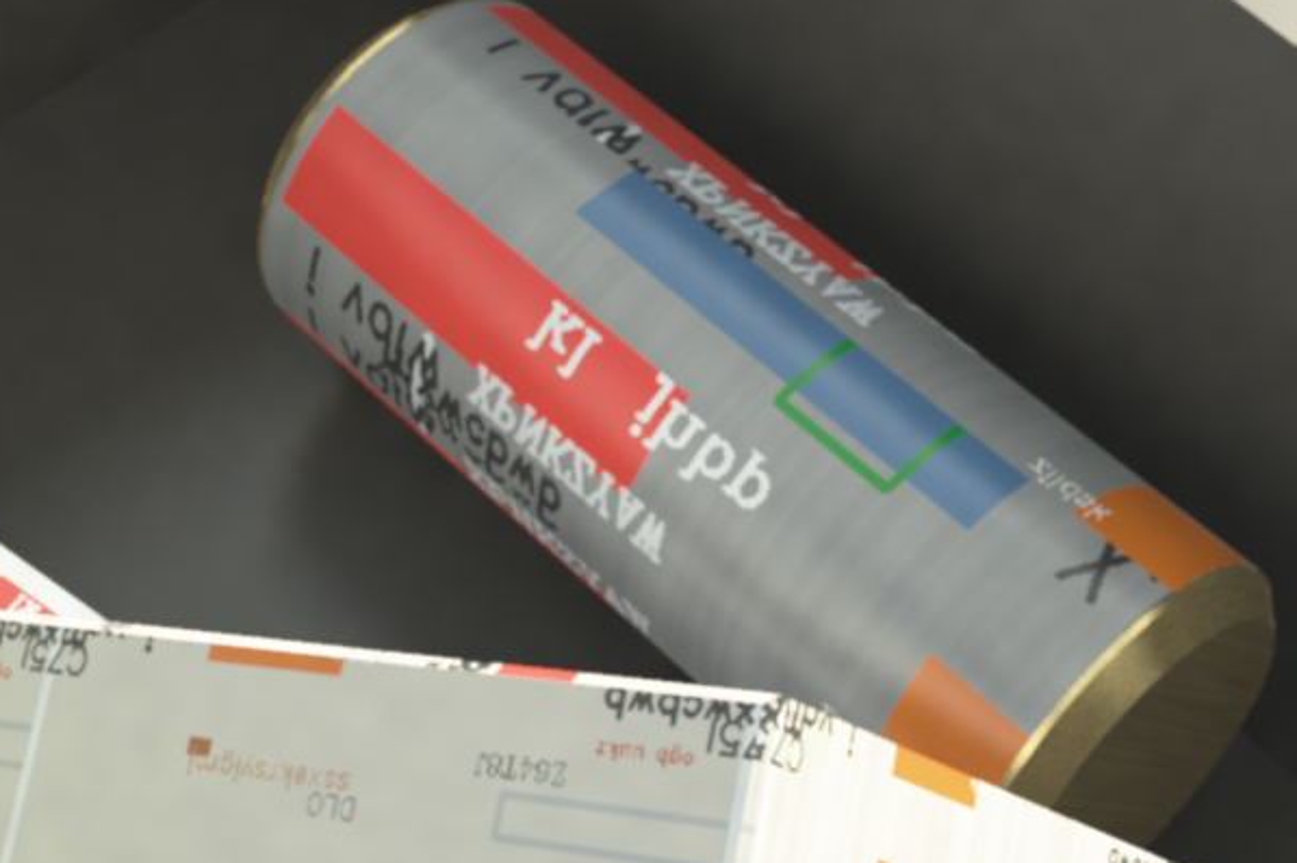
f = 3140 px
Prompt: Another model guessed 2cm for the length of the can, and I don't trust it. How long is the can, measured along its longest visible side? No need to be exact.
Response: Approximately 14cm.

